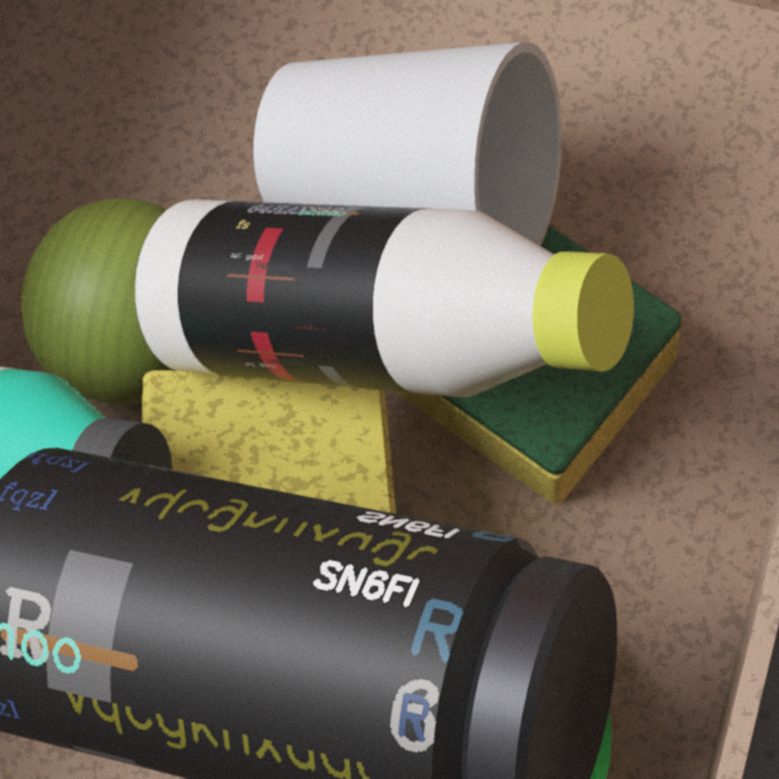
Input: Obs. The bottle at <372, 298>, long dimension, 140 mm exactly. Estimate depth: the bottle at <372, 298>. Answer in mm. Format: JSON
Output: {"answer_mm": 576}
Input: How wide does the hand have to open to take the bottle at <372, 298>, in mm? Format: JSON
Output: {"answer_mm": 48}
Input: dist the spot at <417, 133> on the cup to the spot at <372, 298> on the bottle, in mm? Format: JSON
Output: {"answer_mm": 76}
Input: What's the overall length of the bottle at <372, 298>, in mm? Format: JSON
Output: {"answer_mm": 140}
